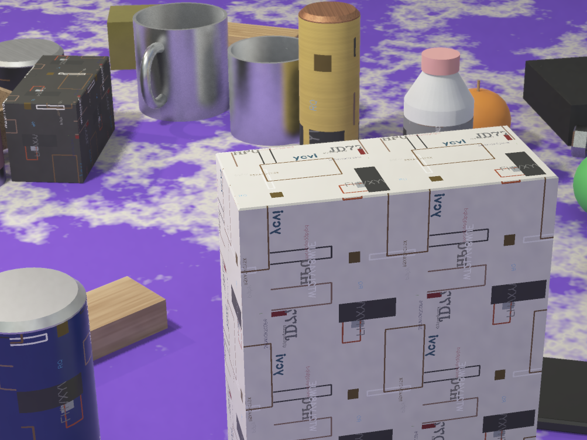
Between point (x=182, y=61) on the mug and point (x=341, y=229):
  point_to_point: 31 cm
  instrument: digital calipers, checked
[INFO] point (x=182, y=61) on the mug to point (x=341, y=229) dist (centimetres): 31
